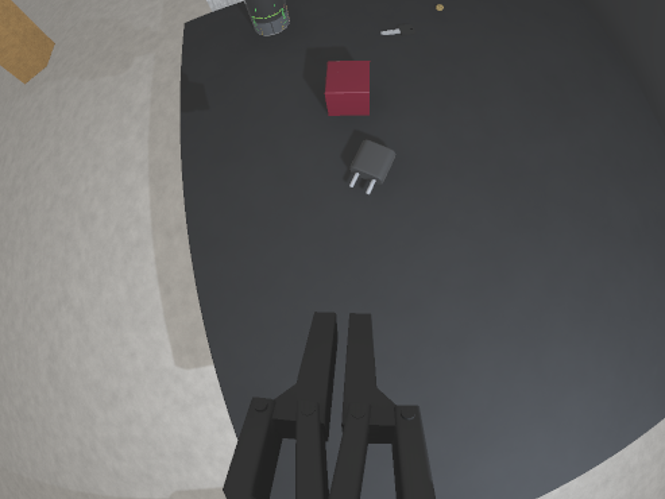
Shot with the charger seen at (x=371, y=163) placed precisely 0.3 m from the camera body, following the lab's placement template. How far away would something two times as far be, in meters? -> 0.6 m
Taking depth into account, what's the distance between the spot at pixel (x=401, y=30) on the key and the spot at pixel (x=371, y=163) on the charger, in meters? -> approximately 0.203 m
